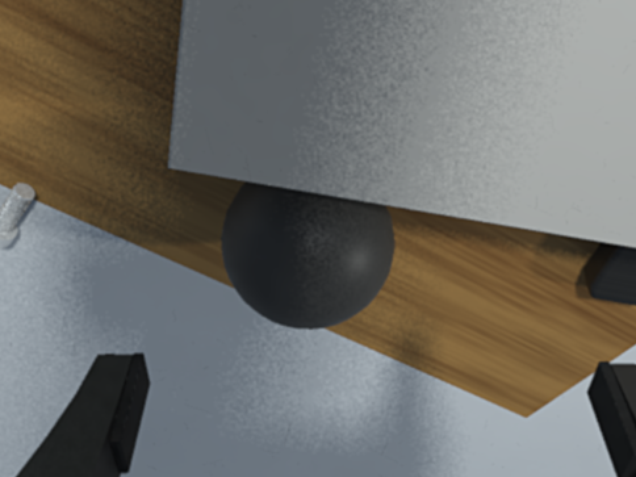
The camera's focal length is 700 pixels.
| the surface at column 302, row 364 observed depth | 327 mm |
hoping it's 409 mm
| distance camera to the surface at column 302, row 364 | 327 mm |
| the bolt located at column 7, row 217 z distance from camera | 255 mm |
